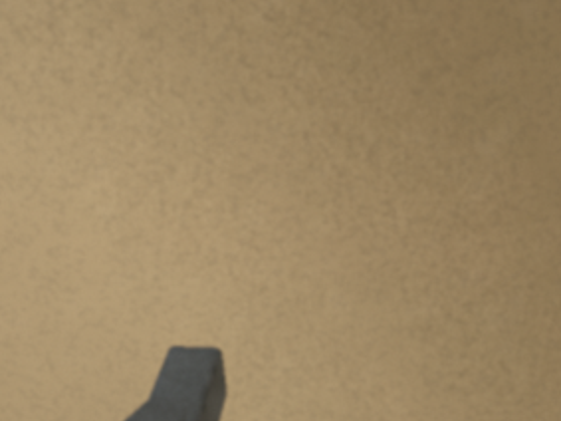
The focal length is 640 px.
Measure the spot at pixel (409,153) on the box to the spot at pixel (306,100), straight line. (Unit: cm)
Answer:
2.9cm
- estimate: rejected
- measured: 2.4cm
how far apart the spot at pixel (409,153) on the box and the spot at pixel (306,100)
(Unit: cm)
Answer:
2.4cm
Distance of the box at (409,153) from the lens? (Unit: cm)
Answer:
13.1cm
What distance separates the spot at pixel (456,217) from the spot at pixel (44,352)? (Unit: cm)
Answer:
10.9cm
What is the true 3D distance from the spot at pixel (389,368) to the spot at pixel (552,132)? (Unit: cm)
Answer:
7.2cm
